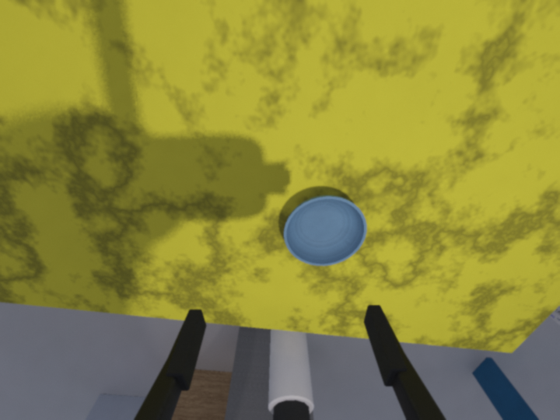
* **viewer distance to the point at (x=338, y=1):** 20 centimeters.
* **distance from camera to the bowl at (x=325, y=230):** 30 centimeters.
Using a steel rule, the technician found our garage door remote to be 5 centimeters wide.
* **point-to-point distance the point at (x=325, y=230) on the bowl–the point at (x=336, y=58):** 18 centimeters.
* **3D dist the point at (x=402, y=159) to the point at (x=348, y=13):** 15 centimeters.
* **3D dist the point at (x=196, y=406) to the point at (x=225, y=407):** 21 centimeters.
